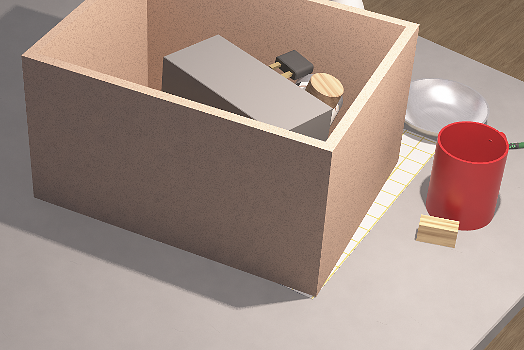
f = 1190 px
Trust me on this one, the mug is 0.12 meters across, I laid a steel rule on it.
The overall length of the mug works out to 0.18 meters.
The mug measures 0.12 meters across.
